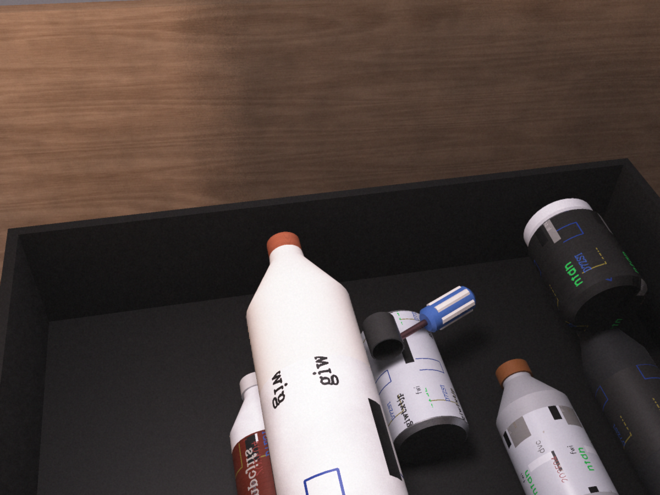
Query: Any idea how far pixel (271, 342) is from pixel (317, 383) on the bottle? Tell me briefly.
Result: approx 0.056 m
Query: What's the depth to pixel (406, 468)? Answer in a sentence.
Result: That's 0.632 m.
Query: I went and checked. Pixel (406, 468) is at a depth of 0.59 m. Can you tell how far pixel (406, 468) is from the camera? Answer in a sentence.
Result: The depth is 0.59 m.
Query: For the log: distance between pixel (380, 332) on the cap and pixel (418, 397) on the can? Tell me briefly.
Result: Straight line: 0.056 m.
